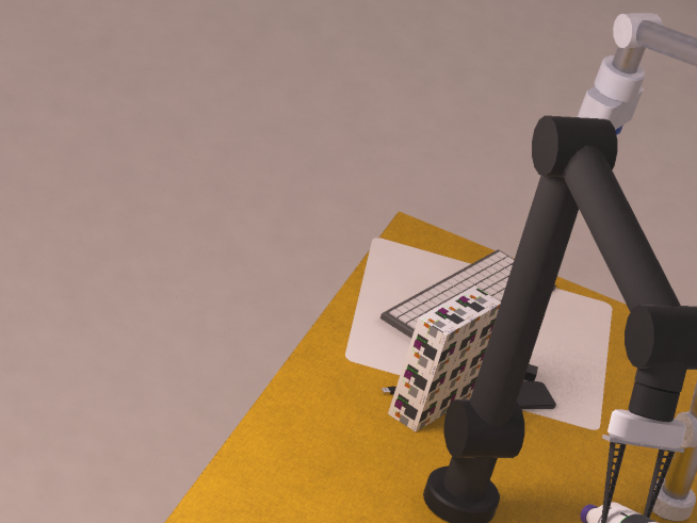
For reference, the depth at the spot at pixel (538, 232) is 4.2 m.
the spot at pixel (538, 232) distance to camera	4.2 m.
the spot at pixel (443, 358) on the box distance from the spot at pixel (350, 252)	1.9 m.
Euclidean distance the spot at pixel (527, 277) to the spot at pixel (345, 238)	2.3 m.
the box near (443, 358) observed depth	4.5 m.
